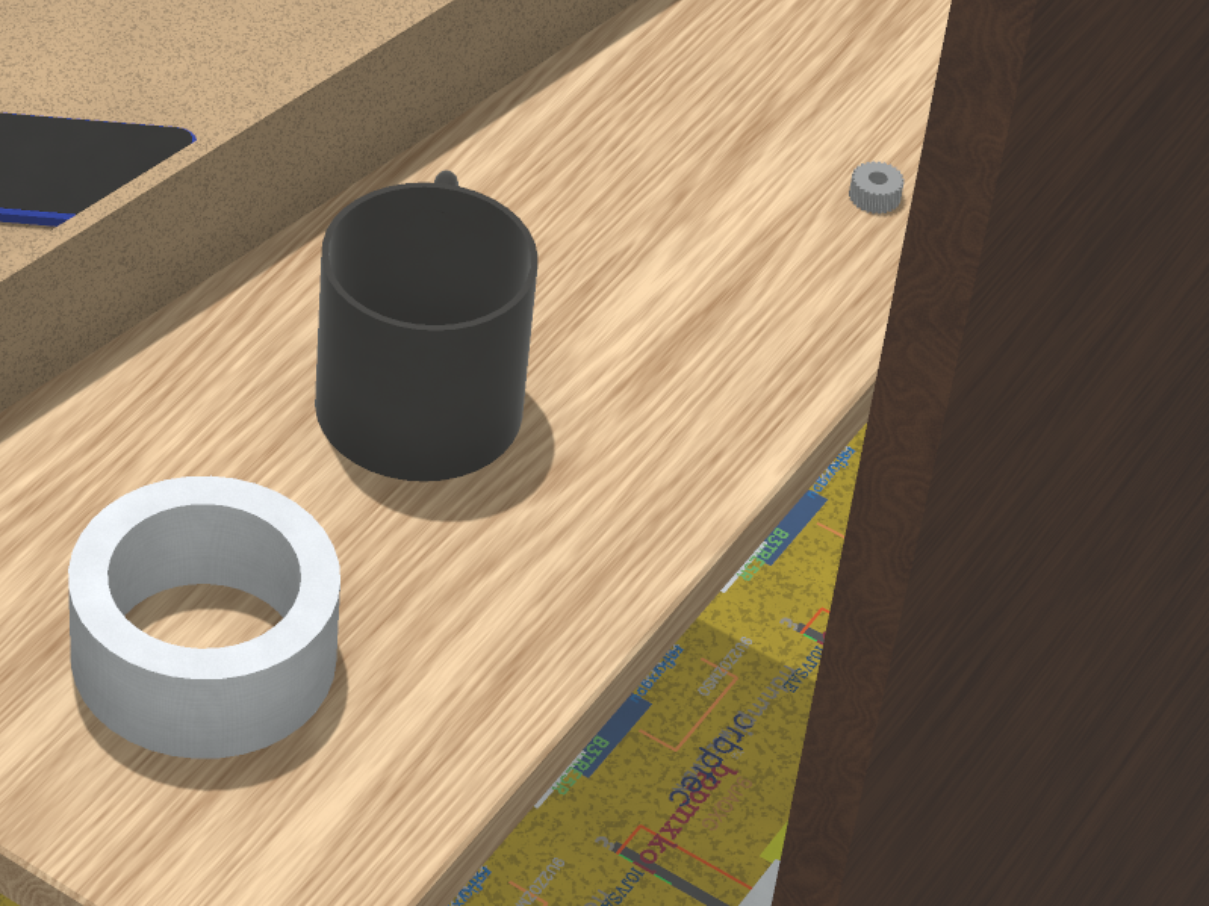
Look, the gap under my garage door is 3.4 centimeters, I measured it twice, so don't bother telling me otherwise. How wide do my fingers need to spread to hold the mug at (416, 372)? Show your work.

Depth ≈ 147.1 cm
Opposite edges: (318, 320), (530, 329)
Span in pixels = √((530 − 318)² + (329 − 320)²) = 212 px
Focal length ≈ 3570 px
True span = depth × span in pixels ÷ focal length = 147.1 × 212 ÷ 3570 = 8.7 cm
